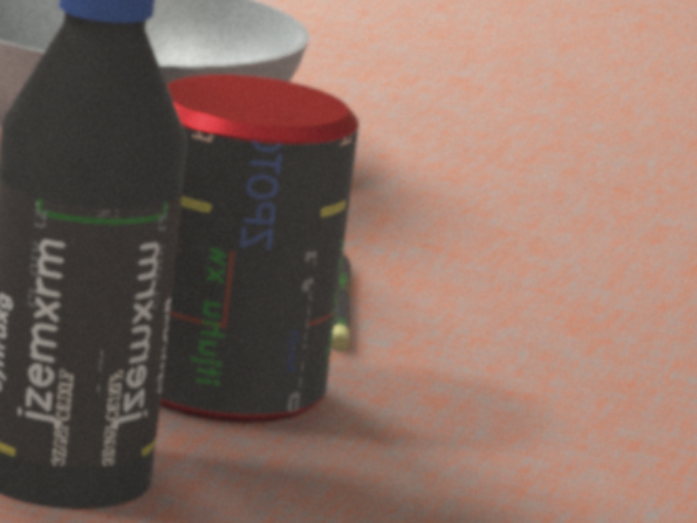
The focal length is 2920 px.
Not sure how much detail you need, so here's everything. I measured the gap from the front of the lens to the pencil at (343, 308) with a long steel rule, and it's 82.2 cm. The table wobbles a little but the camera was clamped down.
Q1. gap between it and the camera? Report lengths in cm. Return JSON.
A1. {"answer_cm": 82.2}

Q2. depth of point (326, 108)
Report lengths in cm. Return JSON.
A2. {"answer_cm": 74}

